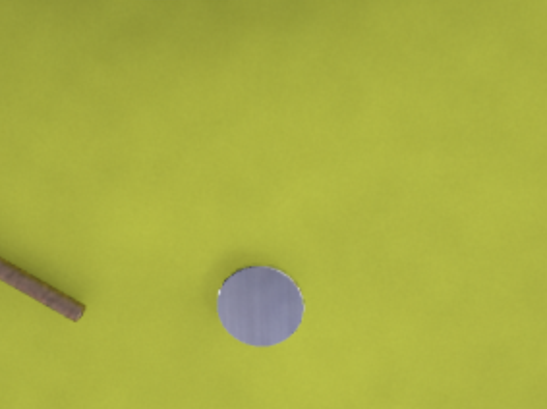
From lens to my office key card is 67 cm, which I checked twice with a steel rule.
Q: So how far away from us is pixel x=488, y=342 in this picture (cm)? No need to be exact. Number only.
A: 13
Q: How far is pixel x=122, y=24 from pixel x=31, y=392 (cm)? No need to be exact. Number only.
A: 8
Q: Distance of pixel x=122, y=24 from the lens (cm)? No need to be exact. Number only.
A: 12
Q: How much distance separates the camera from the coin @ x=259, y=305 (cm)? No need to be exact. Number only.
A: 13
